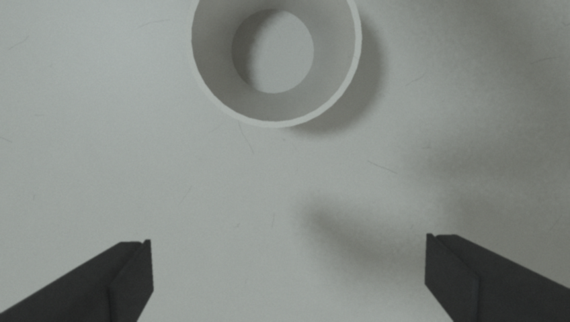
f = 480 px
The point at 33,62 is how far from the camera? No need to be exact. approximately 0.3 meters
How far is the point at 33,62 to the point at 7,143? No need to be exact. approximately 0.05 meters
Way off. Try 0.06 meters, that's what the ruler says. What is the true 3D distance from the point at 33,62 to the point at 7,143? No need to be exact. 0.06 meters
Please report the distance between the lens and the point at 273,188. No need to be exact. approximately 0.34 meters
